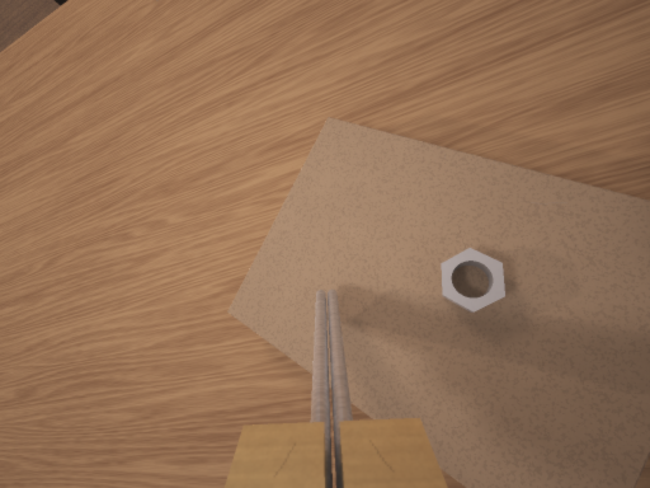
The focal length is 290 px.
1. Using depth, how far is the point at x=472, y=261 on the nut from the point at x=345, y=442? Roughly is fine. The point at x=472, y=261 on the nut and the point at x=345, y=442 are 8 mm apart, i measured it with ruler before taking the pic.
About 8 centimeters, going by the photo. Is 8 mm a typo?
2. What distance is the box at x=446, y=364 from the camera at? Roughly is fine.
11 centimeters
